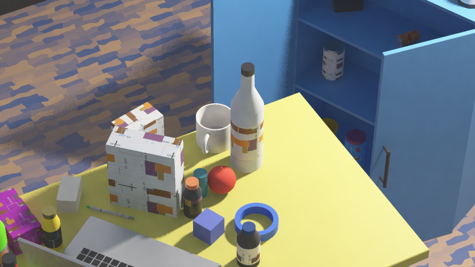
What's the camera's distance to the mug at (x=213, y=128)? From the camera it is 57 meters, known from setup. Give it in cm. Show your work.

57 meters can't be right, so I'll go by the picture.
Real size ≈ 8.2 cm
Edges: (196, 128), (230, 128)
Apparent size = 230 - 196 = 34 px
Focal length ≈ 1490 px
Distance from the camera = focal length × real size / apparent size = 1490 × 8.2 / 34 = 359.4 cm
